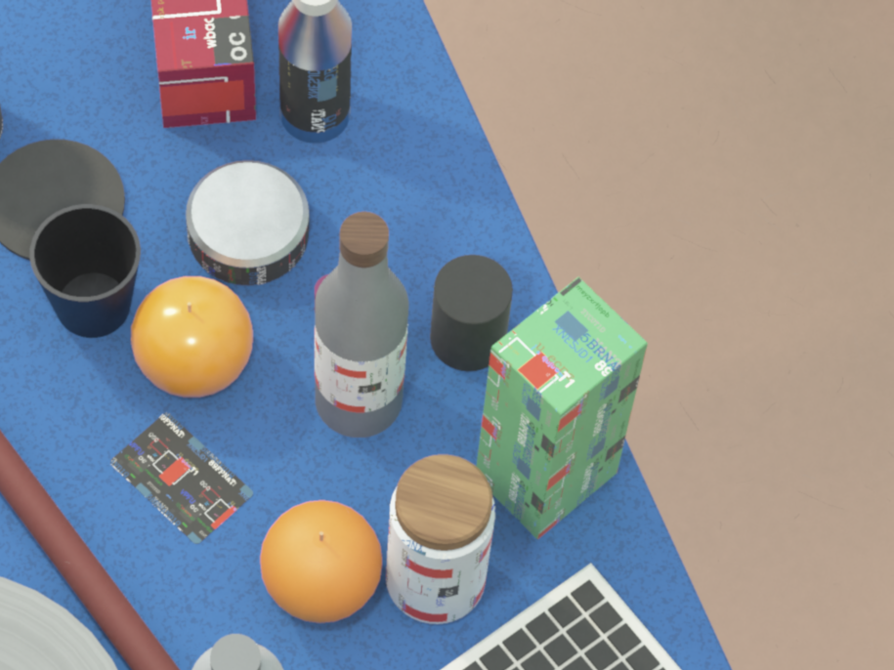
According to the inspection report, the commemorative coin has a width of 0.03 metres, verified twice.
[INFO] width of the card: 0.05 metres
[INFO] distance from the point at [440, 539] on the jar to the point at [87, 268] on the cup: 0.37 metres
